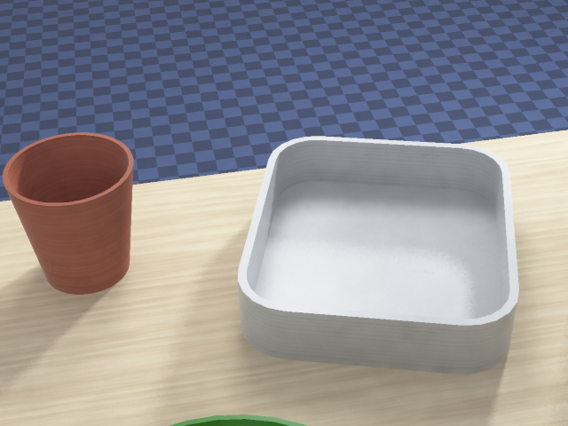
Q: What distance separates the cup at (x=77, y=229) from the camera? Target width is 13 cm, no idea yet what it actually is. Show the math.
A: Real span ≈ 7.0 cm
Edges: (17, 213), (130, 213)
Apparent span = 130 − 17 = 113 px
Focal length ≈ 960 px
Depth = focal length × real span ÷ apparent span = 960 × 7.0 ÷ 113 = 59.5 cm
